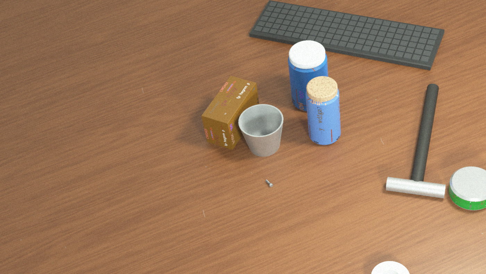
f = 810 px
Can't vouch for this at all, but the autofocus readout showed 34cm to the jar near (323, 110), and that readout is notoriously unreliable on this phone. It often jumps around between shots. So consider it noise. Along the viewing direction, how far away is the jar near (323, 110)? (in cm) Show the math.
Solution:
True size ≈ 6.5 cm
Endpoints: (306, 111), (339, 109)
Apparent size = √((339 − 306)² + (111 − 109)²) = 33 px
Distance = focal length × true size / apparent size = 810 × 6.5 / 33 = 159.5 cm
